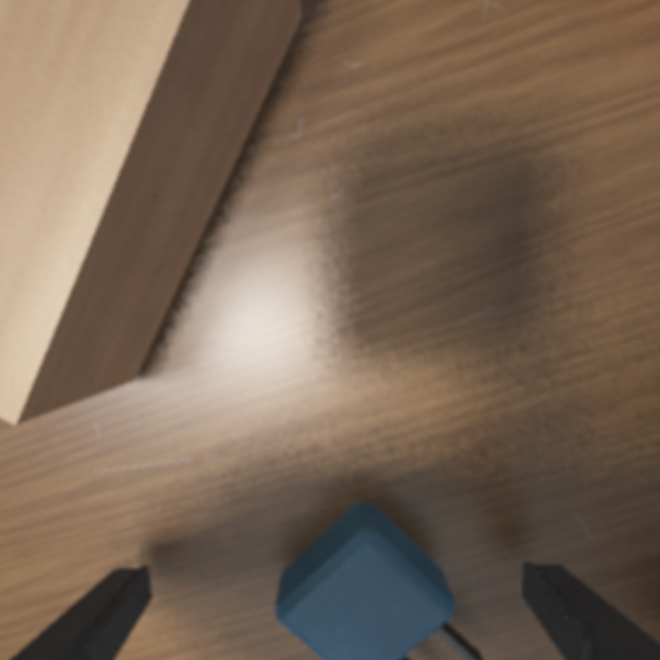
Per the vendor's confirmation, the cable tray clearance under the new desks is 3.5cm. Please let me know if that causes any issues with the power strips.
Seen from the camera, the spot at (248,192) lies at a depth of 10.2cm.
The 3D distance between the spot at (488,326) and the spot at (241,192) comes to 5.6cm.
